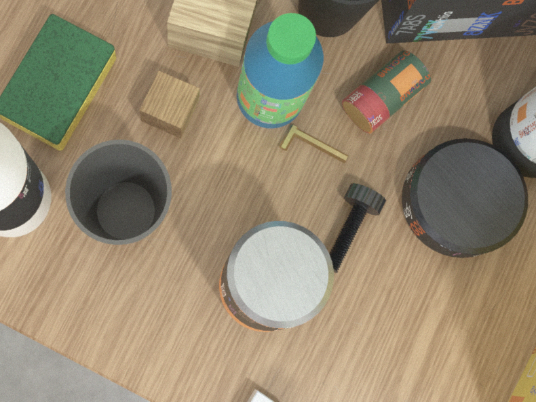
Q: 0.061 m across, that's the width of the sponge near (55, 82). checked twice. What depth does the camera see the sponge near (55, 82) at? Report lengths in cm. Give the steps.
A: True size = 6.1 cm (from the question)
Opposite edges: (21, 61), (90, 101)
Apparent size = √((90 - 21)² + (101 - 61)²) = 80 px
Focal length ≈ 920 px
Distance from the camera = focal length · true size / apparent size = 920 · 6.1 / 80 = 70.2 cm
